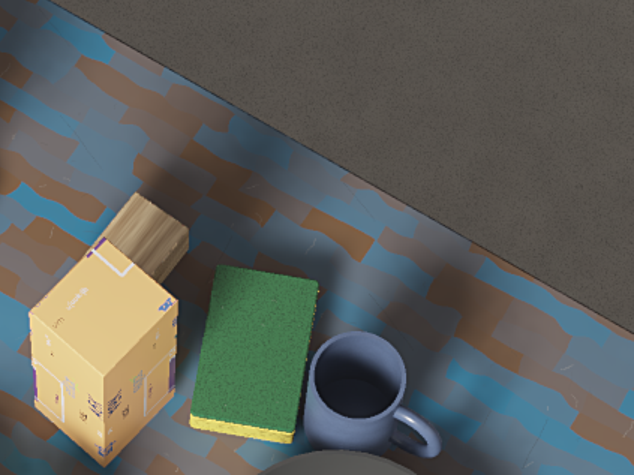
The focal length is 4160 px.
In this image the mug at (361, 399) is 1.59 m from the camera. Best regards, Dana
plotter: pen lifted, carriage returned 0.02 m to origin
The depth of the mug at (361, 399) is 1.59 m.
